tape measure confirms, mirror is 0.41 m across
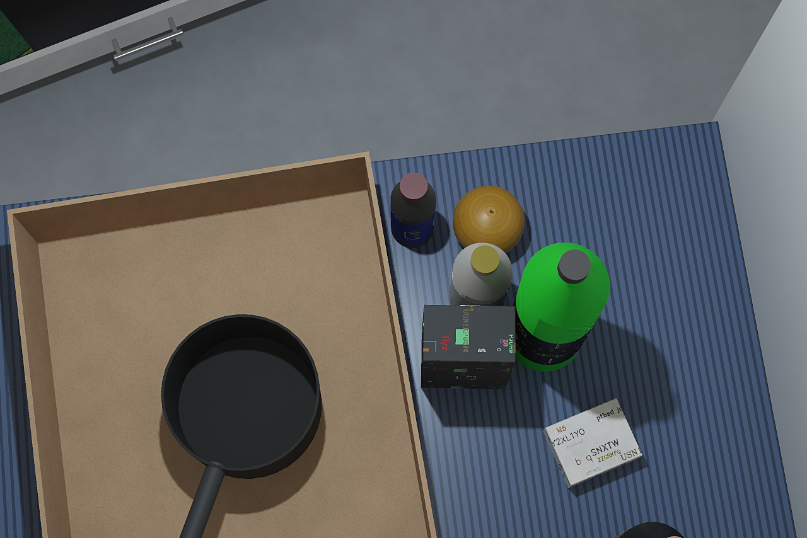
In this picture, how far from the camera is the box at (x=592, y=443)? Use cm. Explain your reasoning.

Real size ~ 9.0 cm
Edges: (555, 458), (629, 427)
Size in pixels = sqrt((629 - 555)**2 + (458 - 427)**2) = 80 px
Focal length ~ 1480 px
Depth = focal length * real size / size in pixels = 1480 * 9.0 / 80 = 166.5 cm
